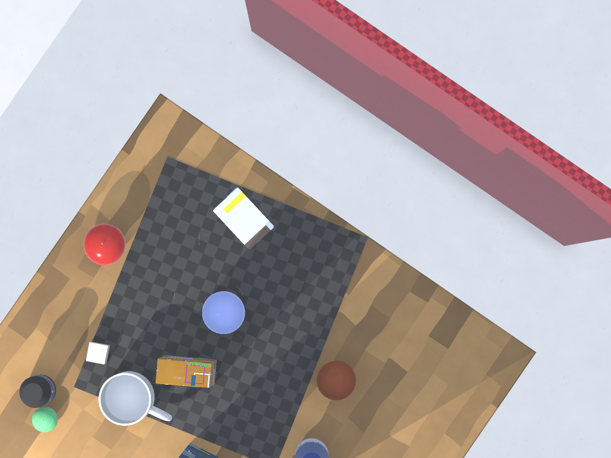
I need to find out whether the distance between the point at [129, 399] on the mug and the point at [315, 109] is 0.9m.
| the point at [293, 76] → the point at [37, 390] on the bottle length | 1.2m |
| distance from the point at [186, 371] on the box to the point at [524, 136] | 0.6m |
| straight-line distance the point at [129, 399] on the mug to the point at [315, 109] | 1m |
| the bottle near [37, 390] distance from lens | 3.4m |
